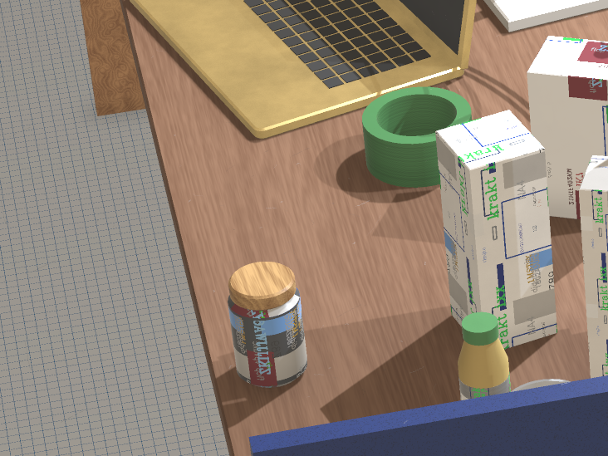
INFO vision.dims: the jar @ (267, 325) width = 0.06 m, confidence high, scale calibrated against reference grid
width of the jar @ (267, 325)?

0.06 m.

